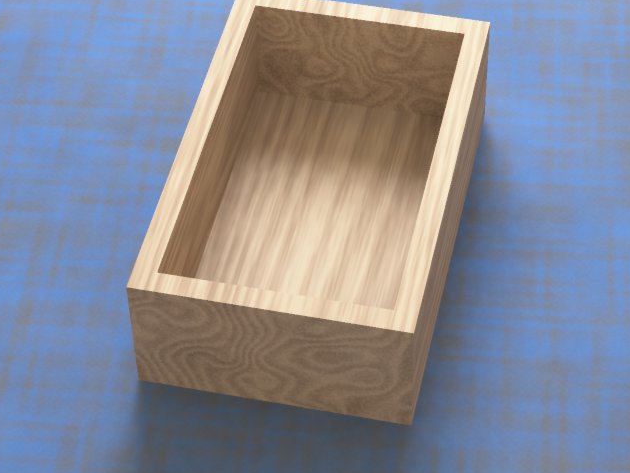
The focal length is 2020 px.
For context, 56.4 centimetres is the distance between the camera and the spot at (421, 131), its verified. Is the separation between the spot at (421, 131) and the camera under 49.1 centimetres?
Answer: no
